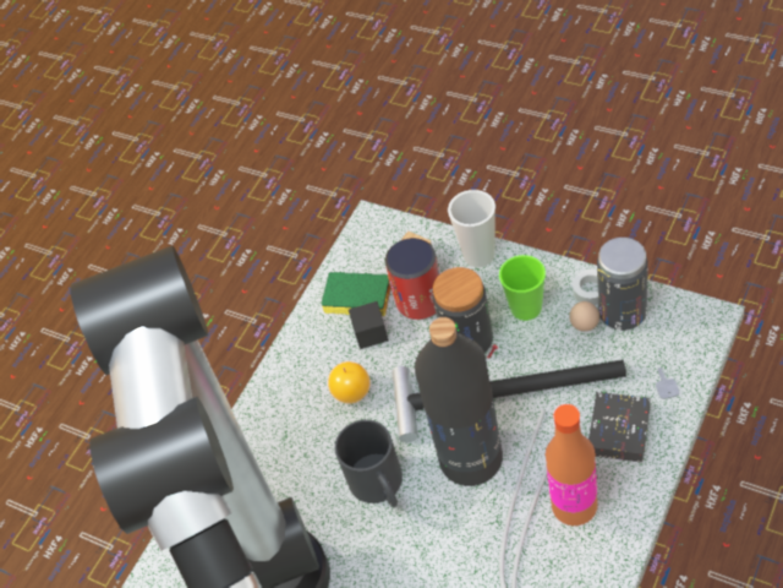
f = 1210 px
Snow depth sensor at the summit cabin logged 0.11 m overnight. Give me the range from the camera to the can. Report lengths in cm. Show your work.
Real size ~ 7.2 cm
Opposite edges: (390, 285), (439, 272)
Apparent size = sqrt((439 - 390)**2 + (285 - 272)**2) = 51 px
Depth = focal length * real size / apparent size = 1210 * 7.2 / 51 = 170.8 cm
